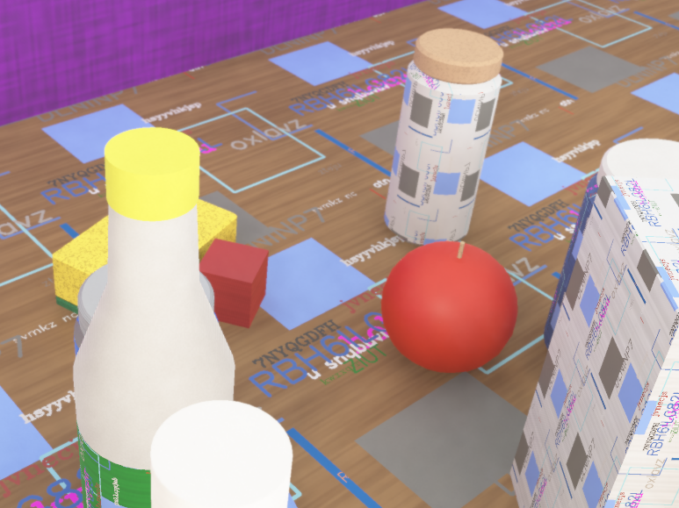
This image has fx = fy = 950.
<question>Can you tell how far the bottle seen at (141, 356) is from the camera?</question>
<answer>about 320 mm</answer>
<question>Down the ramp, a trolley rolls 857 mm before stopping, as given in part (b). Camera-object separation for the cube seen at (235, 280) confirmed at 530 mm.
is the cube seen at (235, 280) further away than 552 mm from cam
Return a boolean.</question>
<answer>false</answer>
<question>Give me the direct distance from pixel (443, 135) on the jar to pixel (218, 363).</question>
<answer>about 298 mm</answer>
